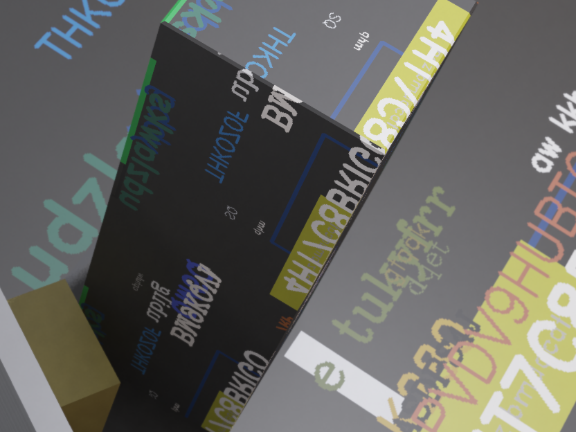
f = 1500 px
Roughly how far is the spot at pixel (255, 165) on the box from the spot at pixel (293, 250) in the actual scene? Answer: 3.7 centimeters
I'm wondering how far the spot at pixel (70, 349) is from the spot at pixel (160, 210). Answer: 7.7 centimeters
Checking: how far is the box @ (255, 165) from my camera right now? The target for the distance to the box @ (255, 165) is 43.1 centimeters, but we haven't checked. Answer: 45.6 centimeters
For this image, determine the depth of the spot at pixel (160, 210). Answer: 49.7 centimeters
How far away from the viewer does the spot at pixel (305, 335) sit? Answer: 63 centimeters
